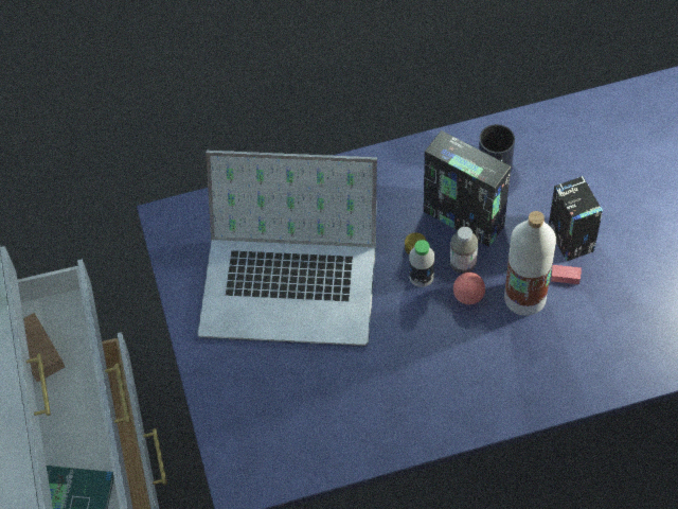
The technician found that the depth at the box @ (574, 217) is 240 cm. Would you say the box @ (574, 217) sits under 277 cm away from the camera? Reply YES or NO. YES.
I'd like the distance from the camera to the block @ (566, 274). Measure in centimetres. The block @ (566, 274) has a depth from the camera of 247 cm.
